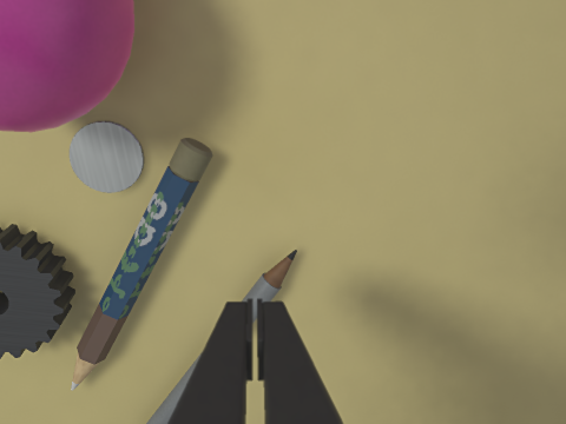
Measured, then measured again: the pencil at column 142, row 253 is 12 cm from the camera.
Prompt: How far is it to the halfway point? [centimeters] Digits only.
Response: 6

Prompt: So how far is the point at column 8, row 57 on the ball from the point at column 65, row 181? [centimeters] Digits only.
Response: 5.4

